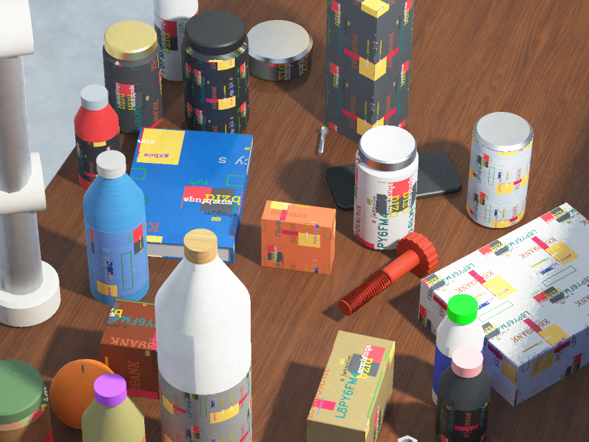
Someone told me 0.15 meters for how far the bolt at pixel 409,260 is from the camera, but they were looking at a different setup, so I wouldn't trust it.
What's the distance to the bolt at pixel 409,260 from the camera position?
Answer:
The z-distance from the camera to the bolt at pixel 409,260 is 2.24 meters.
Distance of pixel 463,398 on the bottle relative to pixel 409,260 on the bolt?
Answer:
Pixel 409,260 on the bolt and pixel 463,398 on the bottle are 0.26 meters apart.
